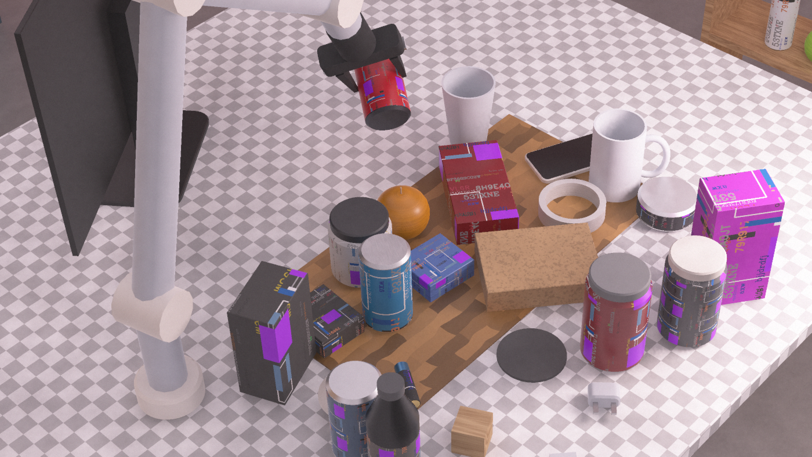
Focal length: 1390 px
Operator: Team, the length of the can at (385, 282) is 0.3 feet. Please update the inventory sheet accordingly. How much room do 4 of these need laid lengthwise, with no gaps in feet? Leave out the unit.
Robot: 1.2
